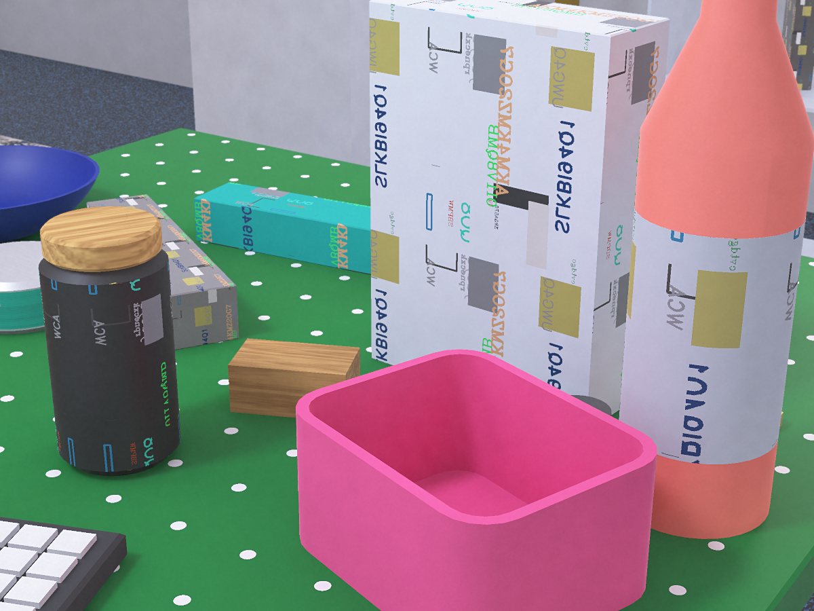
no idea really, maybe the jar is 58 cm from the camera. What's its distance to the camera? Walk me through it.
True span ≈ 6.2 cm
Edge pixels: (46, 345), (173, 336)
Span in the image = sqrt((173 - 46)^2 + (345 - 336)^2) = 127 px
Focal length ≈ 1340 px
Distance from the camera = focal length * true span / span in the image = 1340 * 6.2 / 127 = 65.4 cm
